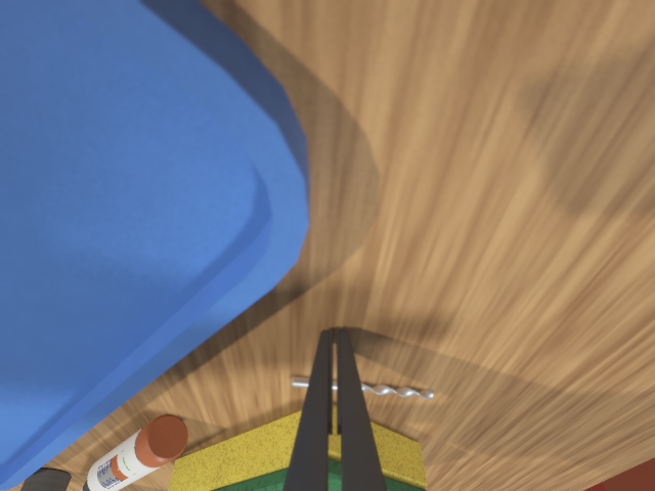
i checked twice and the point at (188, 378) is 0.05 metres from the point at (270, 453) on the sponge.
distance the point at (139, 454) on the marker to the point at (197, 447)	0.05 metres
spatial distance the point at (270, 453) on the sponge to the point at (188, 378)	0.05 metres
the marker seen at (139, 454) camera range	0.16 metres
